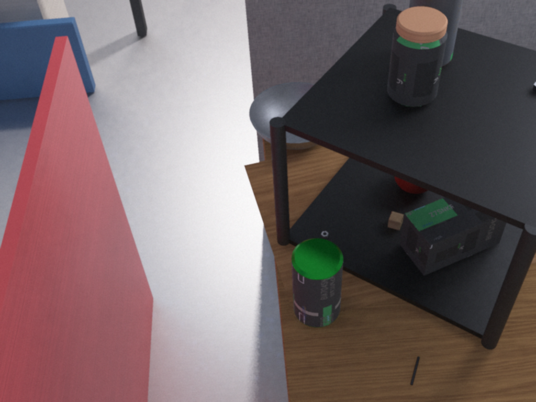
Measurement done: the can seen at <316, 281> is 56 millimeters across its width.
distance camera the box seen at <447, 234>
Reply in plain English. The depth is 792 millimeters.
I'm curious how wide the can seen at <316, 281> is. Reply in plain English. 56 millimeters wide.
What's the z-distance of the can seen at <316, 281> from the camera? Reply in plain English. Depth: 721 millimeters.
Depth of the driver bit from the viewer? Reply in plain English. It's 749 millimeters away.
